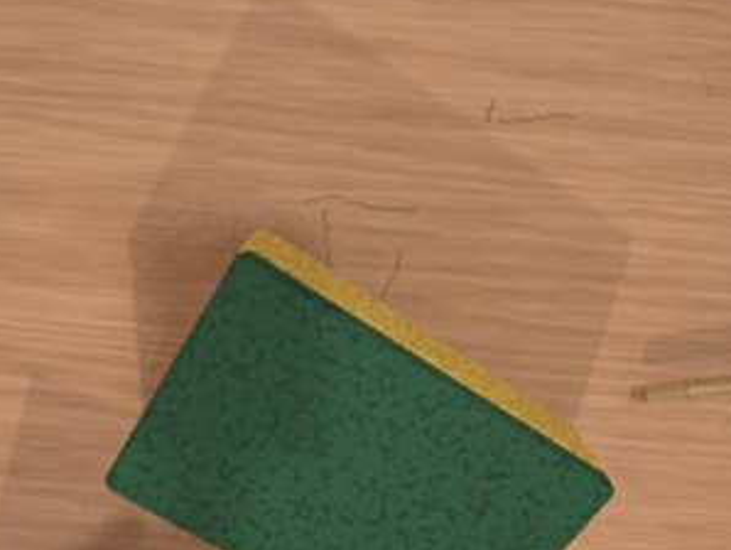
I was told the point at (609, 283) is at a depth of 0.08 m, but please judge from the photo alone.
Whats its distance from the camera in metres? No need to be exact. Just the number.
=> 0.18
